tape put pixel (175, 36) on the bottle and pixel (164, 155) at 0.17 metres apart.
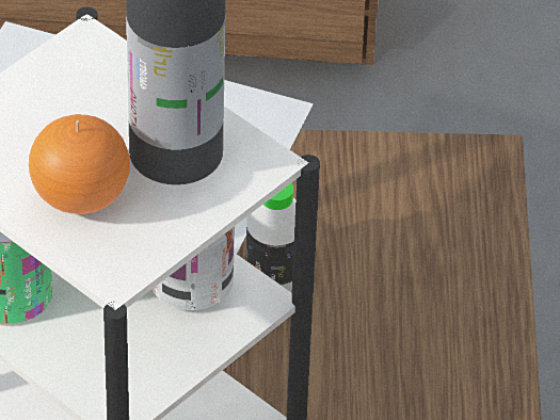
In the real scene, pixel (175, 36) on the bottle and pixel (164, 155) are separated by 0.17 metres, point to point.
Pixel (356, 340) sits 3.36 metres from the camera.
